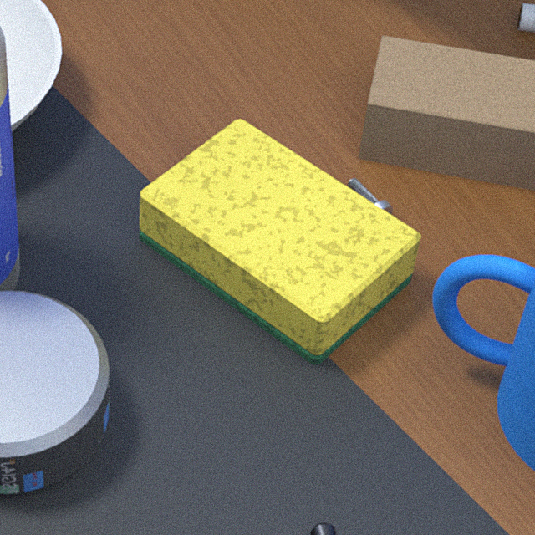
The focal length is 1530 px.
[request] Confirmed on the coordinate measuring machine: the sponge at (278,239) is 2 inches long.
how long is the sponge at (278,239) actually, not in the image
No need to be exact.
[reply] 2 inches
